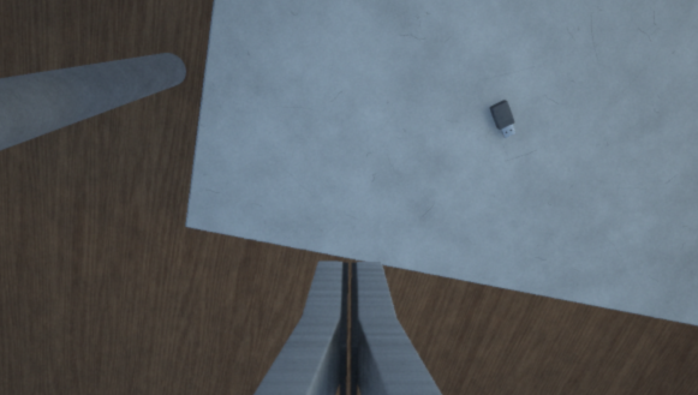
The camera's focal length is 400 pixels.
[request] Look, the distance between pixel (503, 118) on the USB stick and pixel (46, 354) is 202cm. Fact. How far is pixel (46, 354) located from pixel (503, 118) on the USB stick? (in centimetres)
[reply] 202cm
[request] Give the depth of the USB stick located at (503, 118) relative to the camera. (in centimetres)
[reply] 46cm
